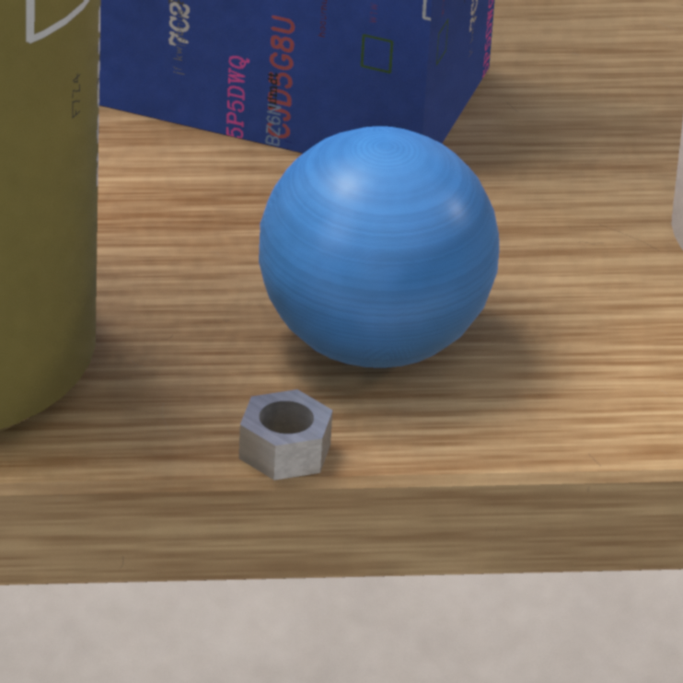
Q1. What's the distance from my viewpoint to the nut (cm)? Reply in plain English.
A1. The camera sees the nut at a depth of 93 cm.

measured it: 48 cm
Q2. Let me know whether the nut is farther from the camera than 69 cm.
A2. No

